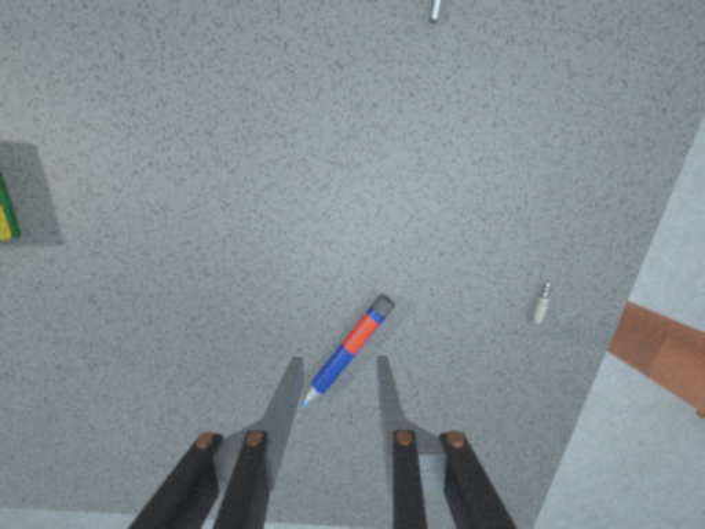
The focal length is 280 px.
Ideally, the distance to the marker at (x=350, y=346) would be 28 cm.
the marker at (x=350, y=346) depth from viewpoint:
24 cm
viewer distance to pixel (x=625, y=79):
21 cm
